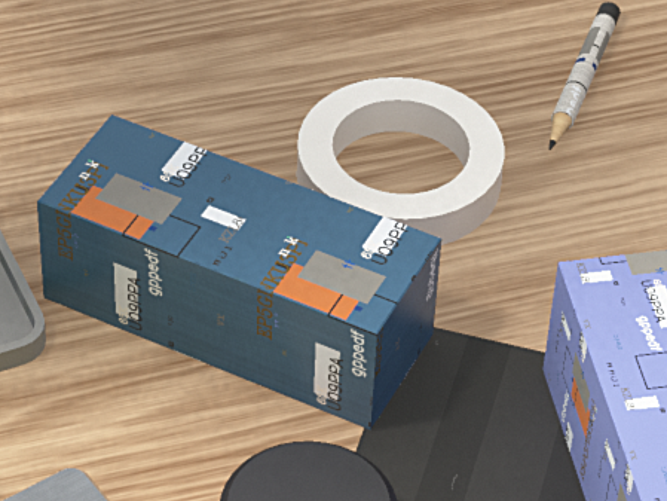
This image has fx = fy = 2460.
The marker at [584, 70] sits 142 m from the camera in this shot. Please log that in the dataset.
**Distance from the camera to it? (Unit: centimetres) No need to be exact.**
I think there's been a mix-up: it looks like 142 cm, not 142 m.

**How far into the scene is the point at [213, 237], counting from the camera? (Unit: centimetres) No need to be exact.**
around 123 cm

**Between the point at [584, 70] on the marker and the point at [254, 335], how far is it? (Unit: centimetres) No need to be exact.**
around 30 cm

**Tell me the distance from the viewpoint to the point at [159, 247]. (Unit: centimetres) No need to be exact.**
around 122 cm

